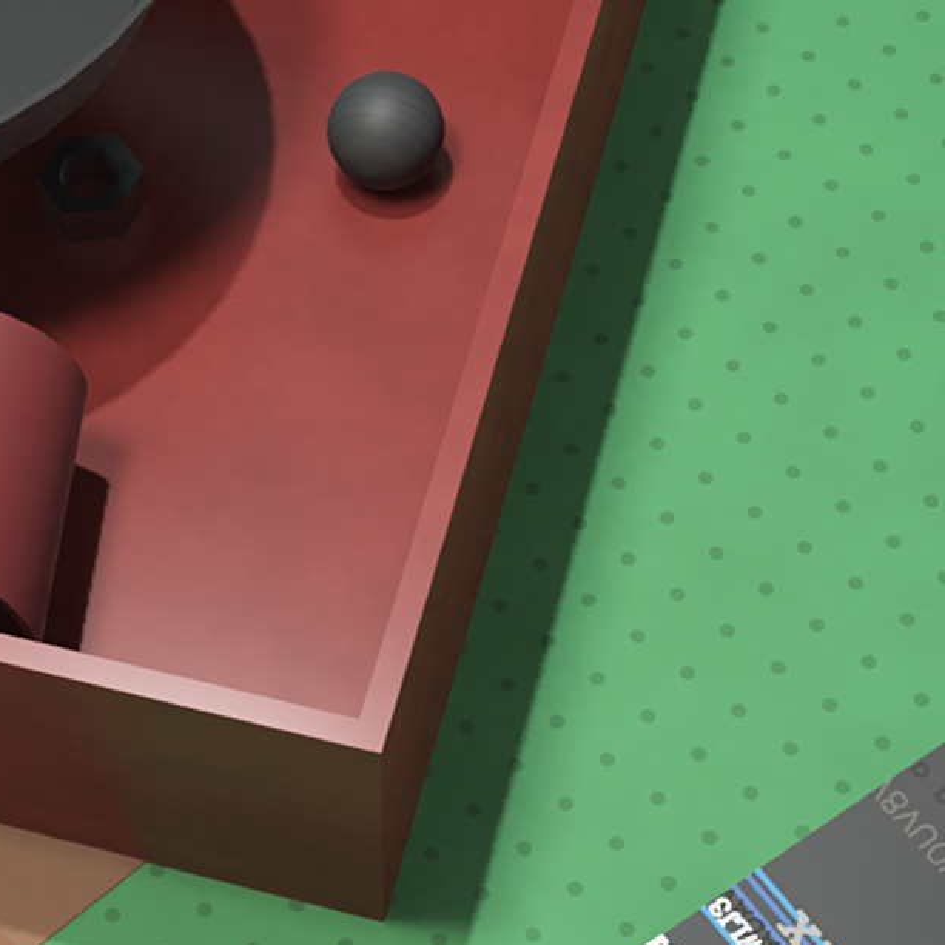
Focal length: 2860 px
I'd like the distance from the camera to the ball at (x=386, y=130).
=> 94.9 cm.
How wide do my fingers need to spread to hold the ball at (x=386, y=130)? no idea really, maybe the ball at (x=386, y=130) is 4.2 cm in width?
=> 3.9 cm.
